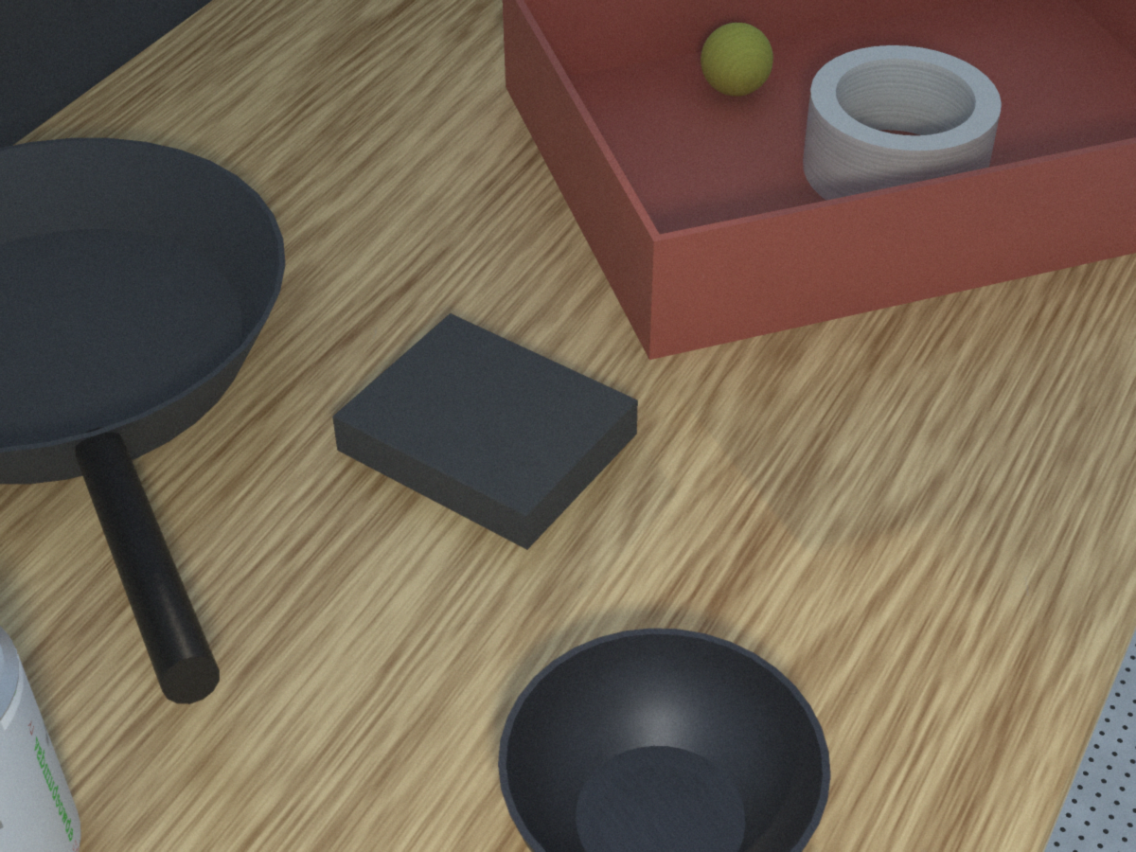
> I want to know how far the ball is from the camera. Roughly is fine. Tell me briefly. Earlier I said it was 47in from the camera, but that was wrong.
Depth: 38in.
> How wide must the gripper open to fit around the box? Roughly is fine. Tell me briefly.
Roughly 5in.
